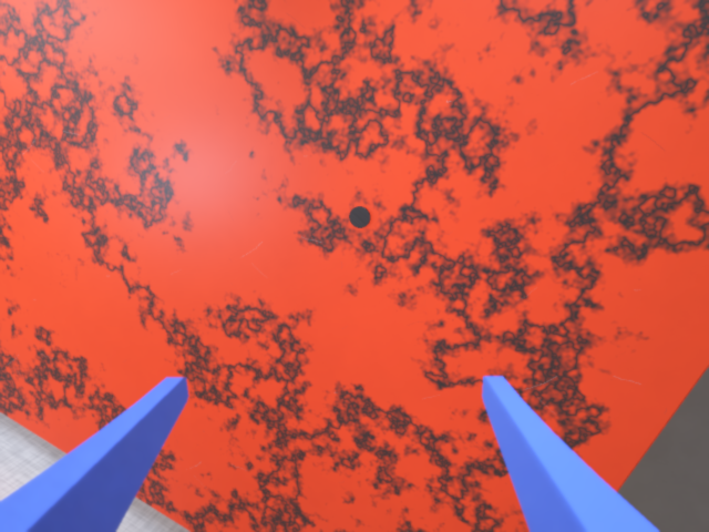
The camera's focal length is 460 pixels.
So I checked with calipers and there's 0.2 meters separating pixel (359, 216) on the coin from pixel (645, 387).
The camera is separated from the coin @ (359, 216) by 0.297 meters.
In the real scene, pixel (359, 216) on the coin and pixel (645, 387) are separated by 0.2 meters, point to point.
